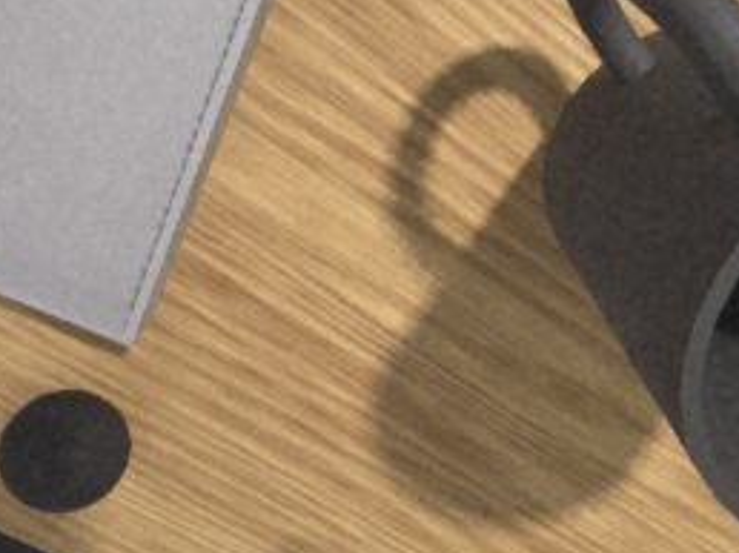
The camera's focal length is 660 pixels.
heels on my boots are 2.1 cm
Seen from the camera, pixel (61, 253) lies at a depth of 21.3 cm.
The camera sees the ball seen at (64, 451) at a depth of 20.5 cm.
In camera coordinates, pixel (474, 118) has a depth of 19.4 cm.
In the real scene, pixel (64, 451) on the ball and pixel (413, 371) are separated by 11.3 cm, point to point.
